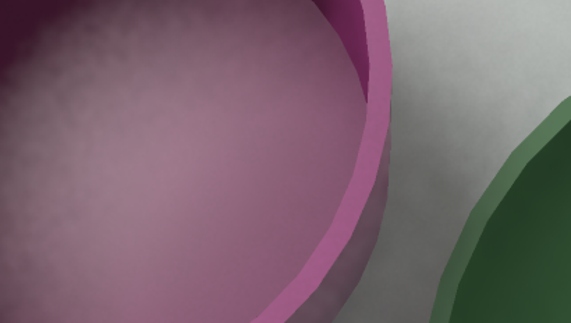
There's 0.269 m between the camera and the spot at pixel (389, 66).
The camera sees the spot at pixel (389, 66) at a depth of 0.269 m.
